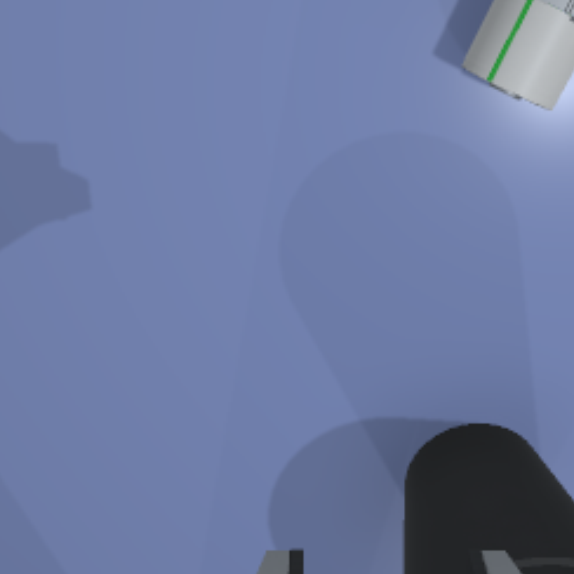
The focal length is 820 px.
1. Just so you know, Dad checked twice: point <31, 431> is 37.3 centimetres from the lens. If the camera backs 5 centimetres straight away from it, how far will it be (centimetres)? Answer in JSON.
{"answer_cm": 42.3}
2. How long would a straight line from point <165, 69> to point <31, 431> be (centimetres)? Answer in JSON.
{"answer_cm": 17.2}
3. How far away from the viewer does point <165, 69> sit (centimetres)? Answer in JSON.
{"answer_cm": 31.5}
